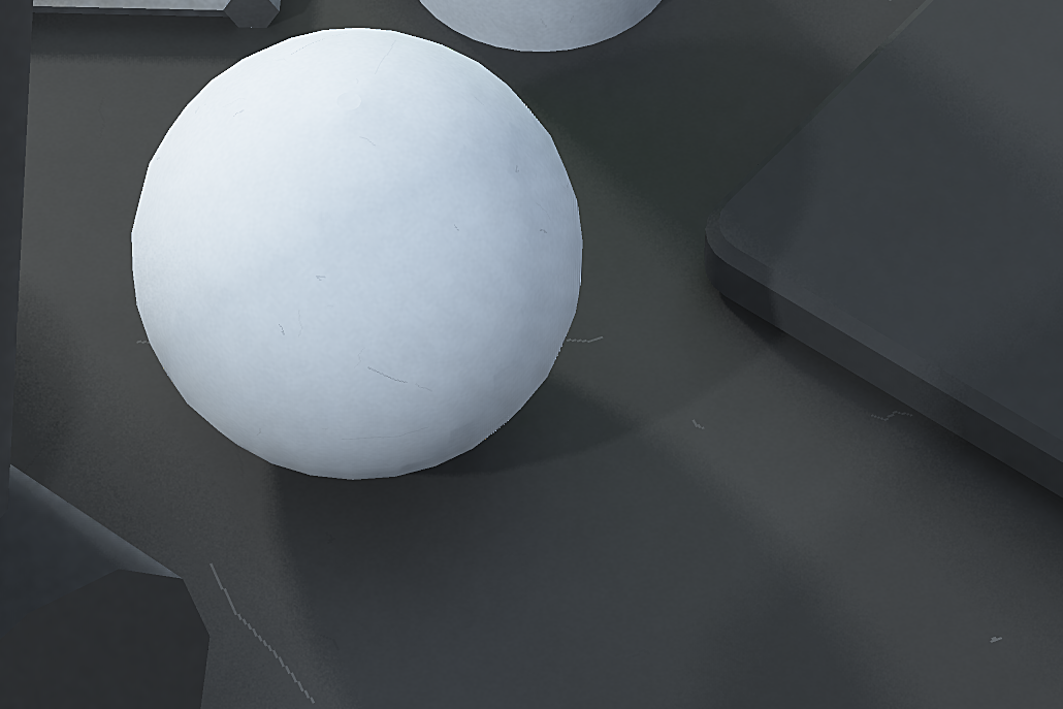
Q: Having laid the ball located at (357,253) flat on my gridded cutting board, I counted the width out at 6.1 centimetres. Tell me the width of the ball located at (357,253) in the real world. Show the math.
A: True size = 6.1 cm (from the question)
So the width is 6.1 cm.
